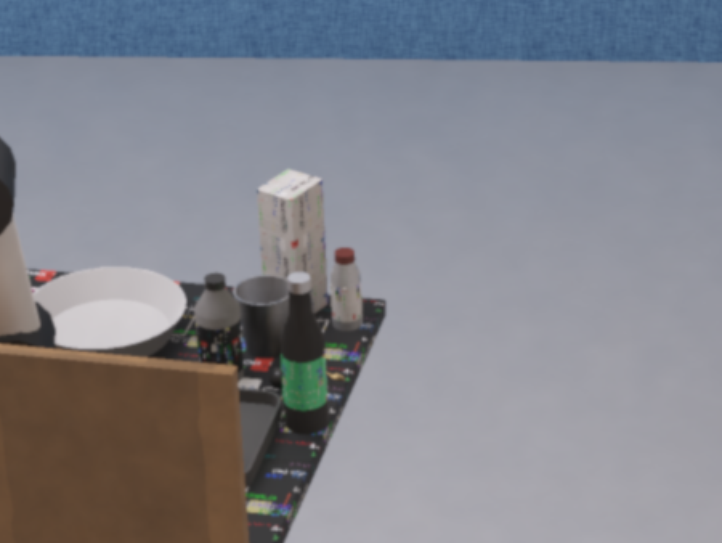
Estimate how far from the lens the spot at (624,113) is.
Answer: 6.58 m
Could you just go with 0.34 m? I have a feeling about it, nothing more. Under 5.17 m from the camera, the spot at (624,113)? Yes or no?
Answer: no
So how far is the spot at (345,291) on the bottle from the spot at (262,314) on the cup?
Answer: 0.15 m
